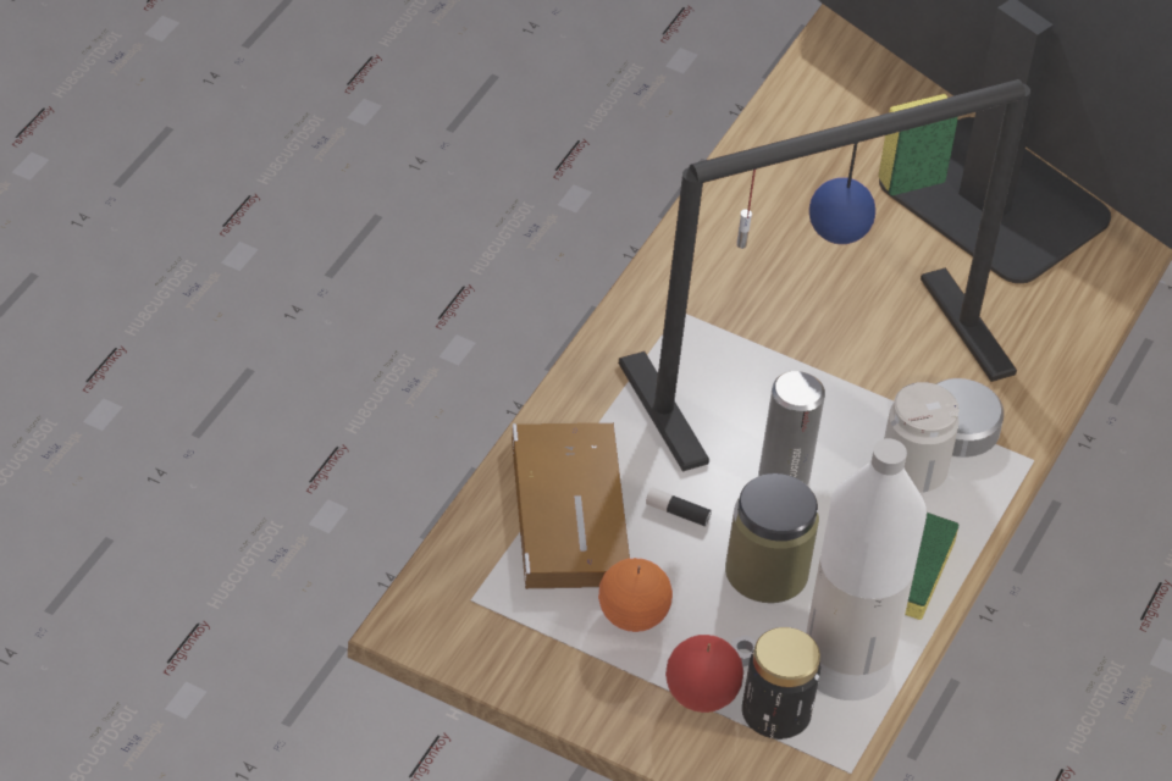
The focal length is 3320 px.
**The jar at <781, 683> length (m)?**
0.11

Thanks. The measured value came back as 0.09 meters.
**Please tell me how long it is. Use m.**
0.09

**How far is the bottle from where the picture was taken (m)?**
2.53

